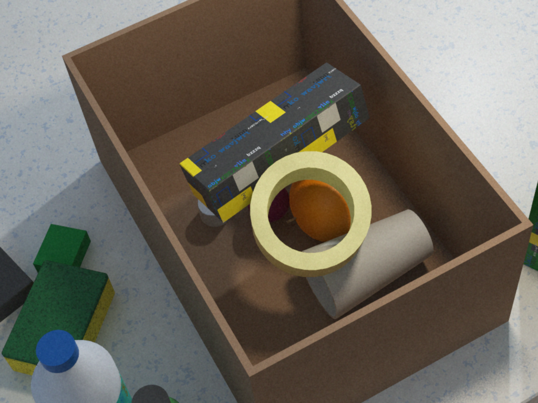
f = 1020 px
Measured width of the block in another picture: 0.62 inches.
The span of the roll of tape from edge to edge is 4.1 inches.
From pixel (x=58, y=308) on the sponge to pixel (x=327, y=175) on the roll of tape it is 11.3 inches.
